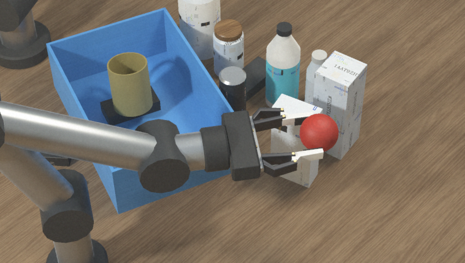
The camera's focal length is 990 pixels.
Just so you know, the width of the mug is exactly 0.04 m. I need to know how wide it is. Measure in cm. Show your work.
Actual size = 4.0 cm (your figure)
So the width is 4.0 cm.
